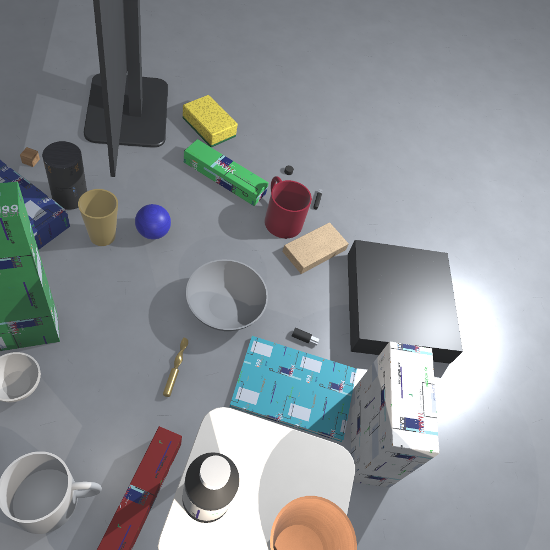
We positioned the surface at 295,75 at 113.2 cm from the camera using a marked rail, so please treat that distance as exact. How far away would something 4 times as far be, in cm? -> 452.8 cm
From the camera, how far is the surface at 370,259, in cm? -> Around 85.5 cm
